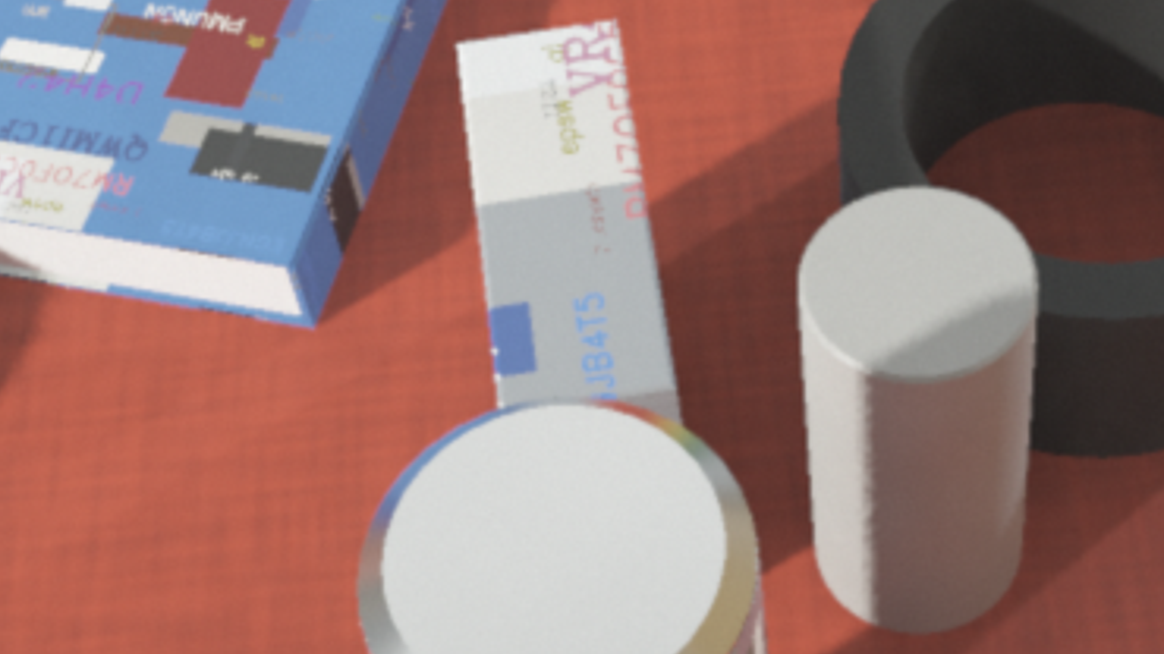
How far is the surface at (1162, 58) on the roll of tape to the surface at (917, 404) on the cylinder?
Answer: They're about 14.6 cm apart.
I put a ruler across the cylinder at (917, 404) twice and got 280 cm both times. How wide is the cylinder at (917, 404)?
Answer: 280 cm can't be right. It looks like about 3.7 cm.
